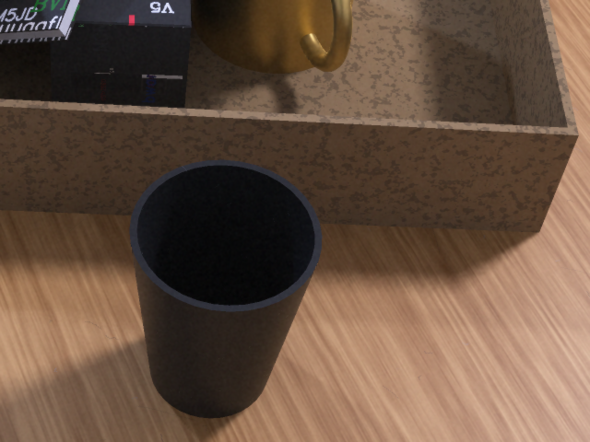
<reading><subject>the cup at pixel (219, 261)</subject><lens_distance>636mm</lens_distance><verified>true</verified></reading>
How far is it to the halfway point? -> Going by the figure you gave, it's 318mm.
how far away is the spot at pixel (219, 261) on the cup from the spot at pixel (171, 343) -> I get 64mm.
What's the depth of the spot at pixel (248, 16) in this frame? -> It's 742mm away.
